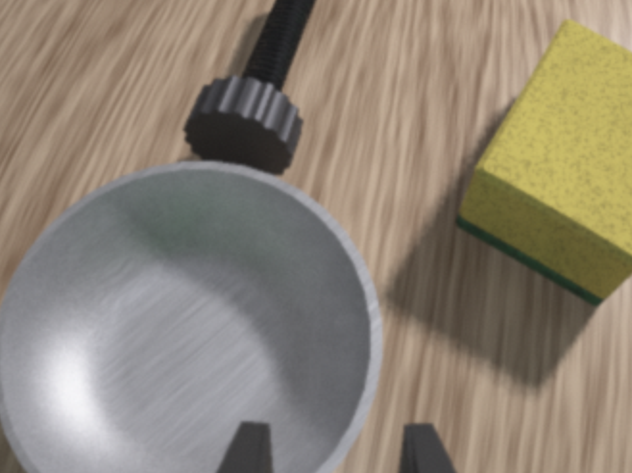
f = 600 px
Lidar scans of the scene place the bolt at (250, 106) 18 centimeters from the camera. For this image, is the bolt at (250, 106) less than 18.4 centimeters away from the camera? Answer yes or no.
Yes.
